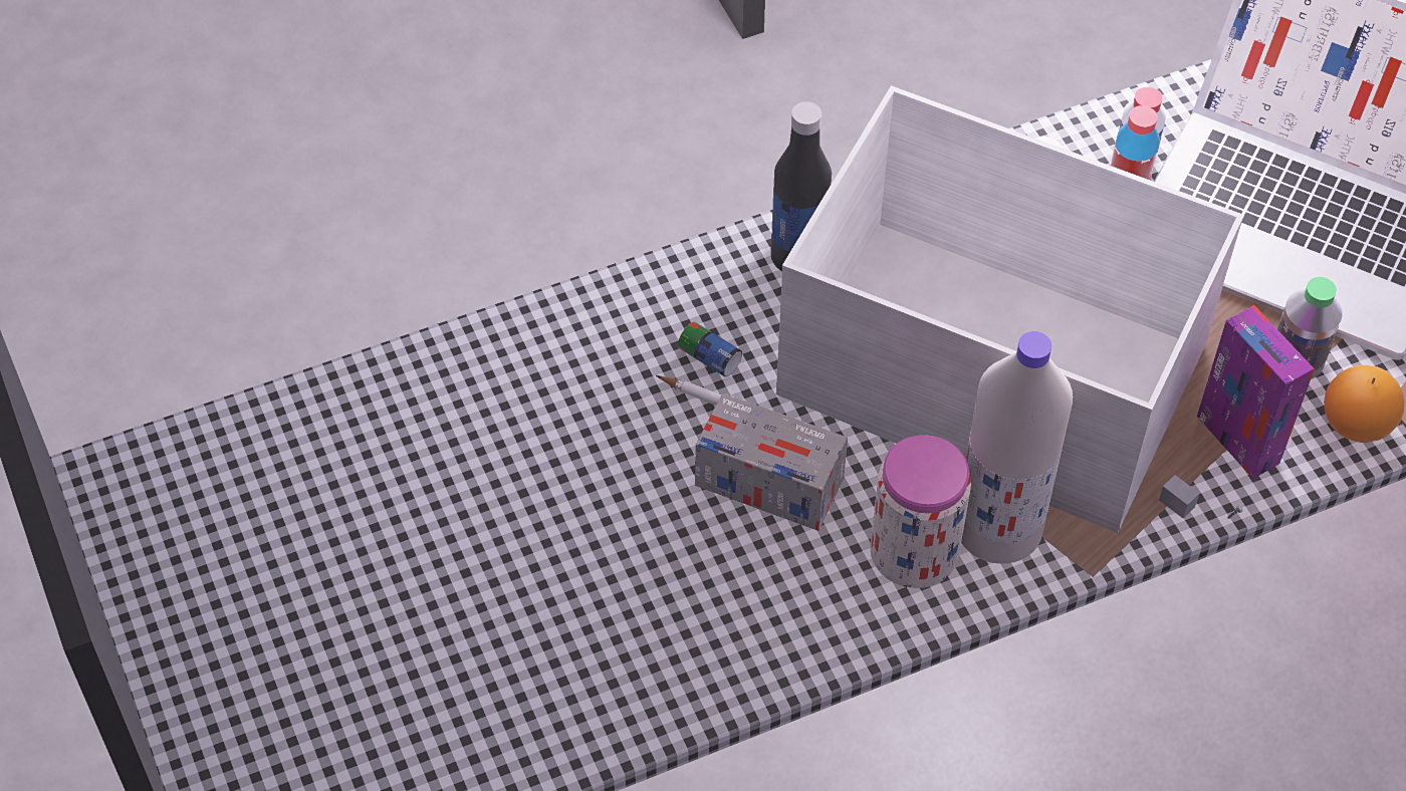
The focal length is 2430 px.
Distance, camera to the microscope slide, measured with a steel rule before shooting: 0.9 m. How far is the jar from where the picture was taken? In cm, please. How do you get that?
True size ≈ 8.7 cm
Edges: (874, 504), (964, 519)
Size in pixels = √((964 − 874)² + (519 − 504)²) = 91 px
Depth = focal length × true size ÷ size in pixels = 2430 × 8.7 ÷ 91 = 232.3 cm
